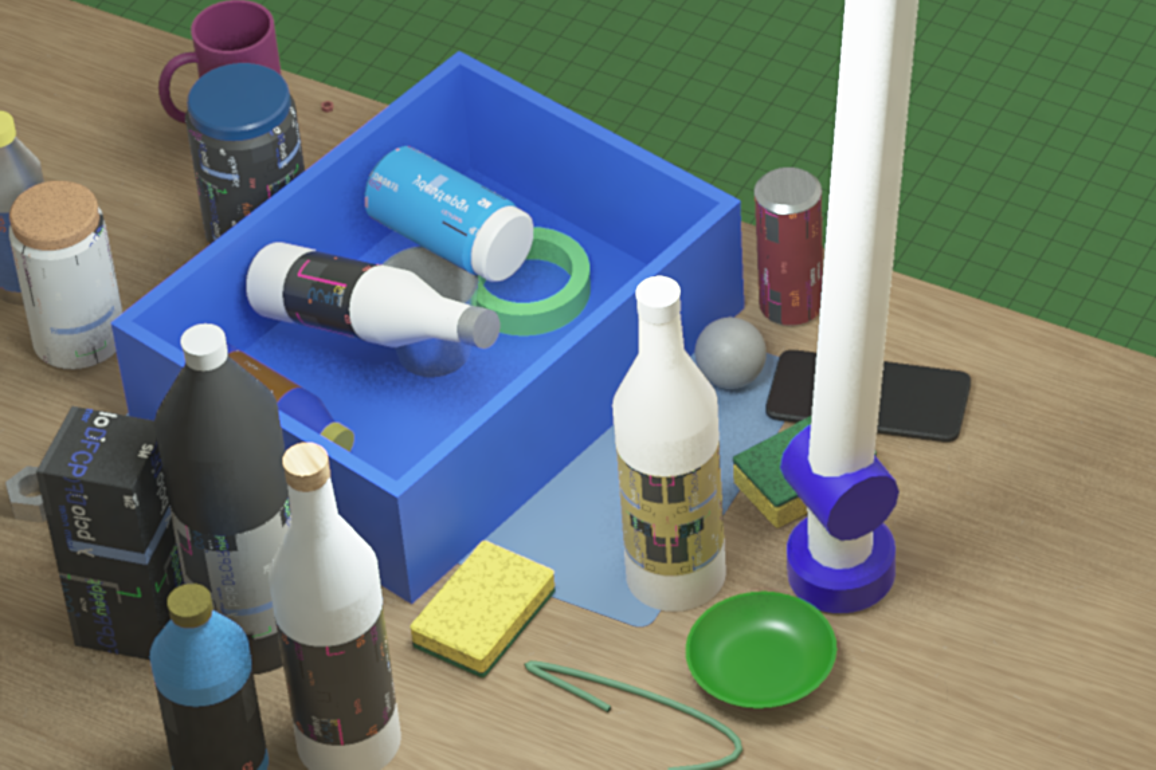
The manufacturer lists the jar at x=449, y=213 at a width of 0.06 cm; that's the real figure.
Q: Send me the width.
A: About 0.06 metres, going by the photo. Is 0.06 cm a typo?
